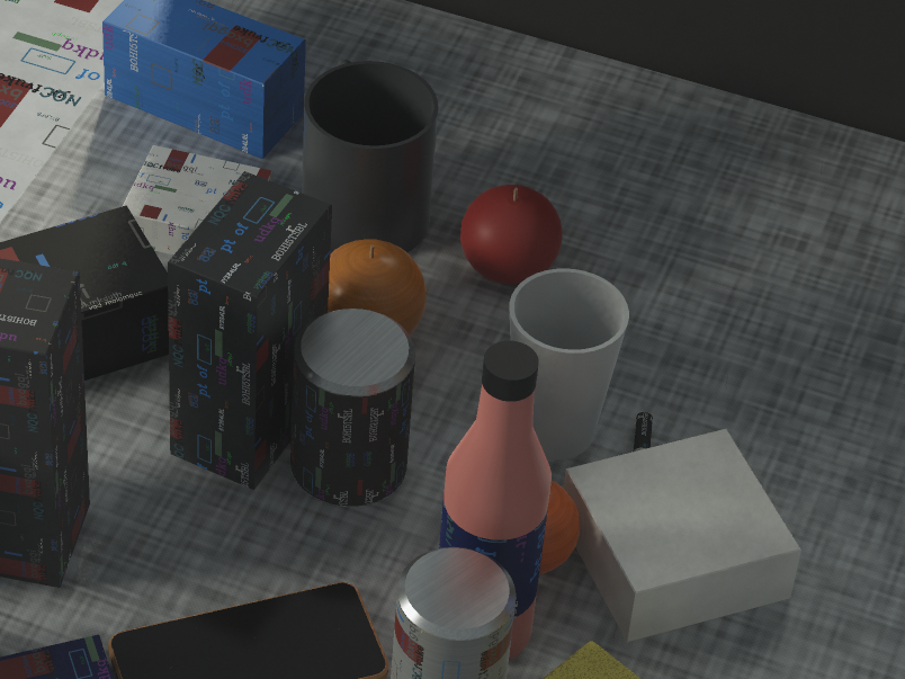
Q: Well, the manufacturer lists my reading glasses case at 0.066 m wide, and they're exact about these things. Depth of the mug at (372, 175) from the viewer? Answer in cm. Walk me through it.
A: True size ~ 8.8 cm
Edge pixels: (302, 155), (434, 160)
Size in pixels = sqrt((434 - 302)**2 + (160 - 155)**2) = 132 px
Focal length ~ 2780 px
Distance from the camera = focal length * true size / size in pixels = 2780 * 8.8 / 132 = 185.3 cm
